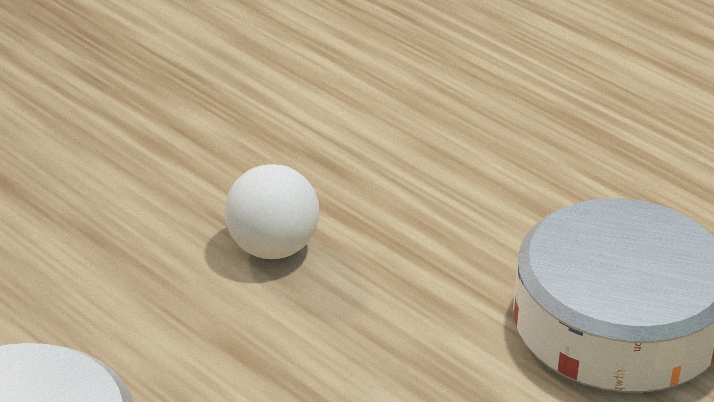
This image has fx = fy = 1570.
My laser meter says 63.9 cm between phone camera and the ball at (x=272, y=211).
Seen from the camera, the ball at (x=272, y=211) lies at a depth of 63.9 cm.
